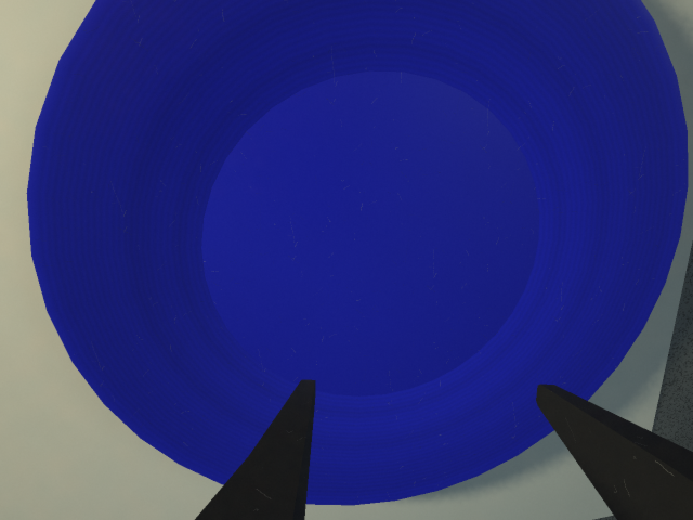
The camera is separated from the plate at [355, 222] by 180 millimetres.
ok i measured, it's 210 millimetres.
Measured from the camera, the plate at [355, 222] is 210 millimetres away.
